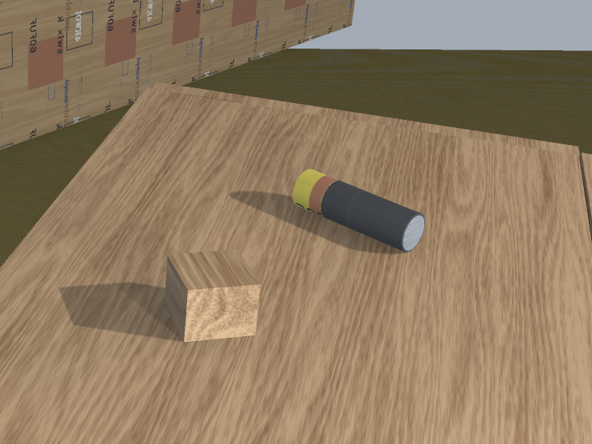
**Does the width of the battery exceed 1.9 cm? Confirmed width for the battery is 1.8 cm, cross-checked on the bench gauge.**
No.

